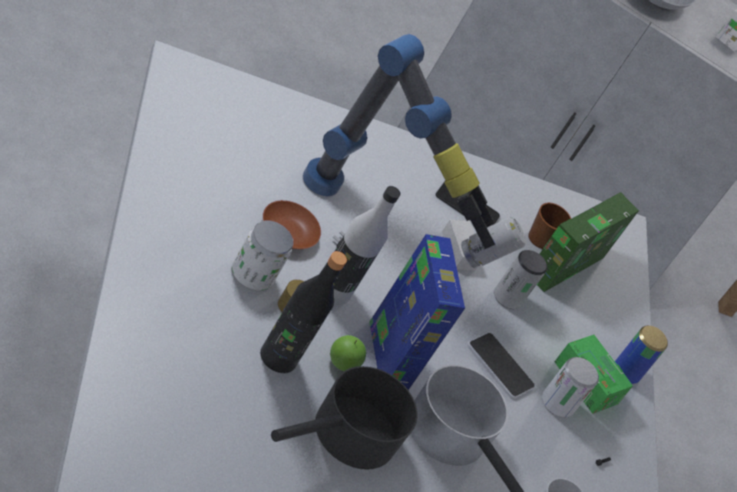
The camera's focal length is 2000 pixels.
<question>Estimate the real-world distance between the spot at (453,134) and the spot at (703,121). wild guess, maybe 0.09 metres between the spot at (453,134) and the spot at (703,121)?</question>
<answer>The direct distance between the spot at (453,134) and the spot at (703,121) works out to 0.72 metres.</answer>
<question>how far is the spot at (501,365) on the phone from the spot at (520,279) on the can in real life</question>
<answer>The direct distance between the spot at (520,279) on the can and the spot at (501,365) on the phone works out to 0.19 metres.</answer>
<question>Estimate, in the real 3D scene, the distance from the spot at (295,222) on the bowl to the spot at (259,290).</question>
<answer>In the real scene, the spot at (295,222) on the bowl and the spot at (259,290) are separated by 0.22 metres, point to point.</answer>
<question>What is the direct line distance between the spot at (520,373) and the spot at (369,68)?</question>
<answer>Going straight from the spot at (520,373) to the spot at (369,68) covers 2.02 metres.</answer>
